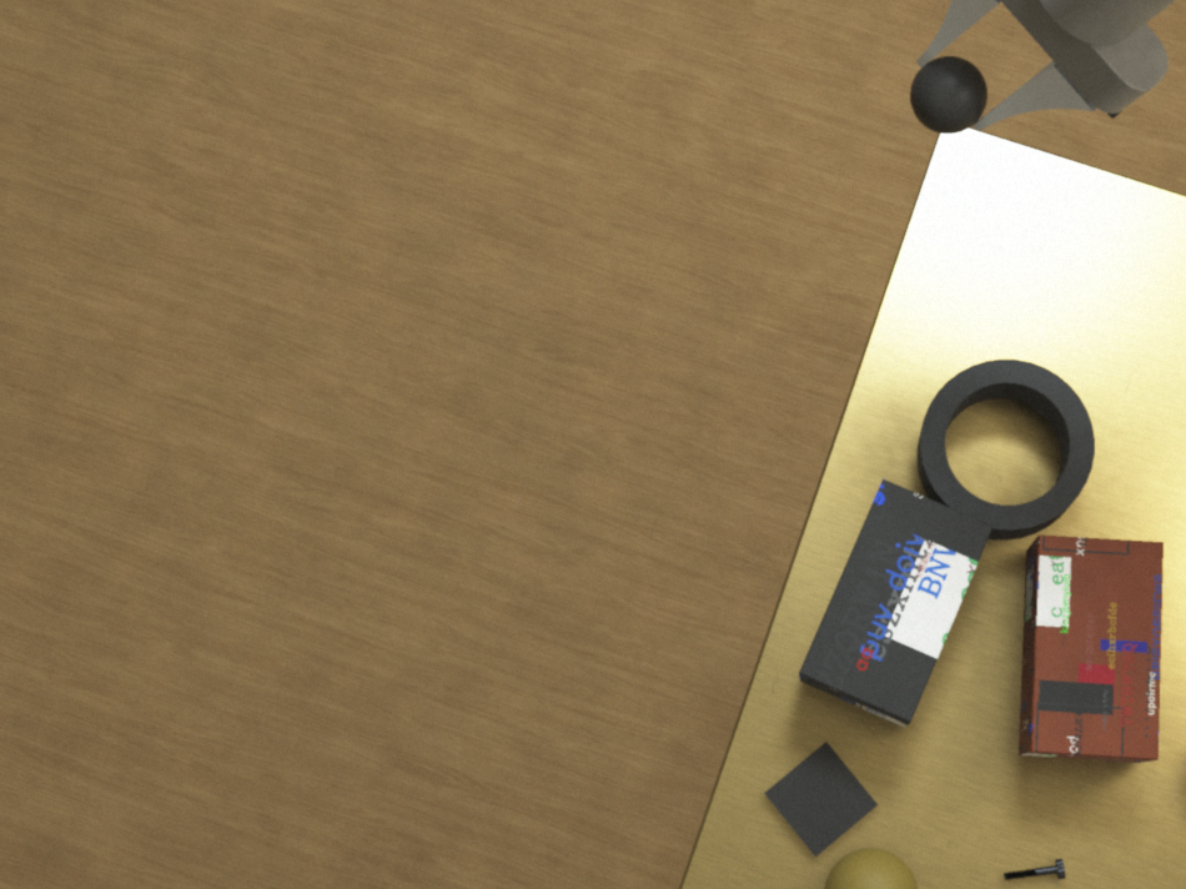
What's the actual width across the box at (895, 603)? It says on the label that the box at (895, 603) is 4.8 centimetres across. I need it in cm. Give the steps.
Actual span ≈ 4.8 cm (your figure)
No estimate is needed, so the answer is 4.8 cm.
